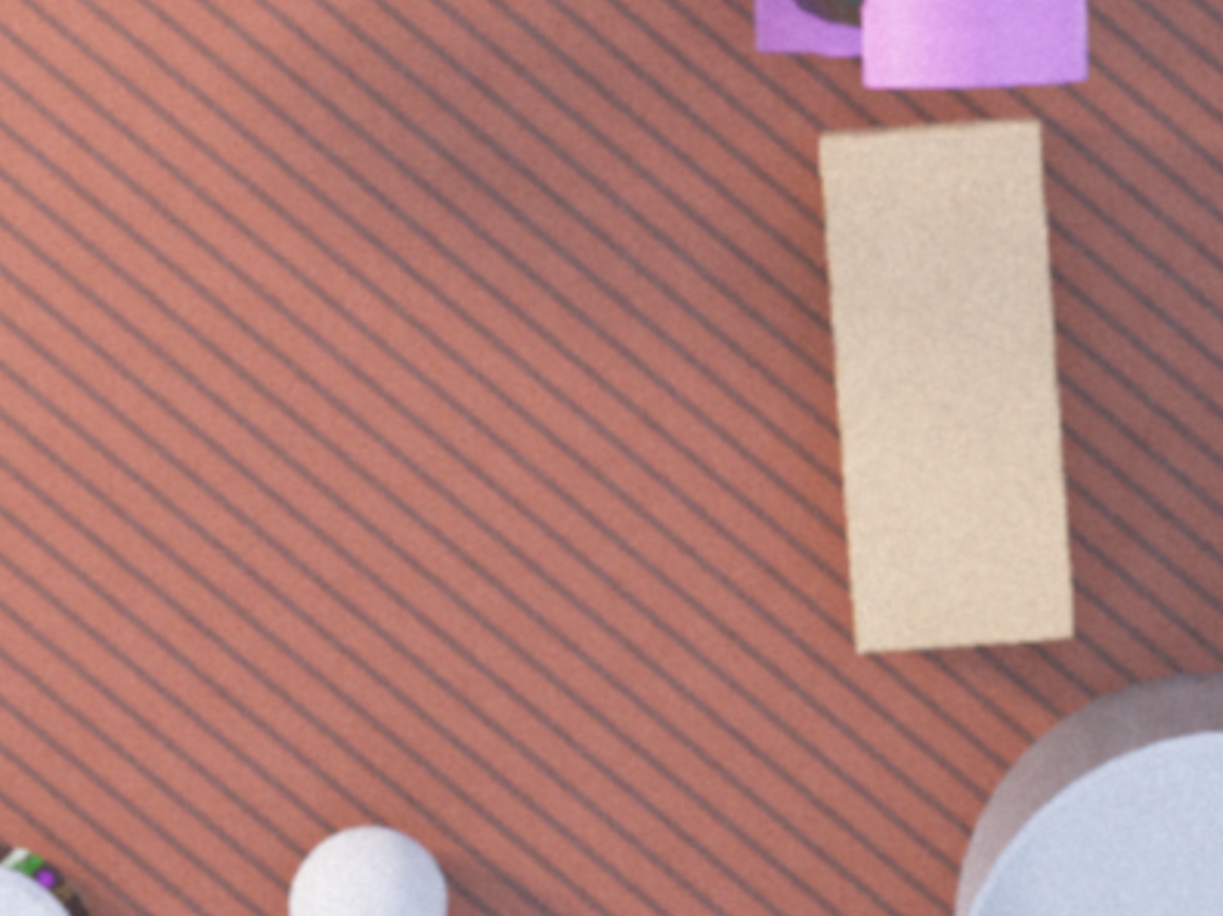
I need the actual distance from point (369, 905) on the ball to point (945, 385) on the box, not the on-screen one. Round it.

0.3m

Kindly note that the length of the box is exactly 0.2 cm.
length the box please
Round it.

It looks closer to 0.2m, so I'd double-check that 0.2 cm.

